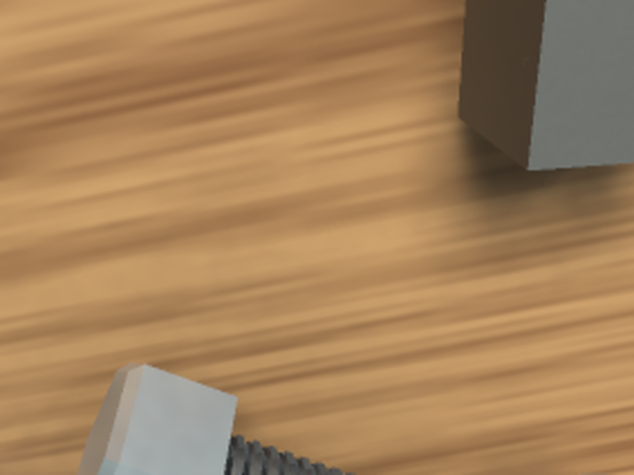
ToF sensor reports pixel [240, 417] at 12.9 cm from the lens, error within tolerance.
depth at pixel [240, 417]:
12.9 cm.
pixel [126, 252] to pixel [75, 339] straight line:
1.6 cm.
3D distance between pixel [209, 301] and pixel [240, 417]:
2.1 cm.
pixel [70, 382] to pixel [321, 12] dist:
6.3 cm.
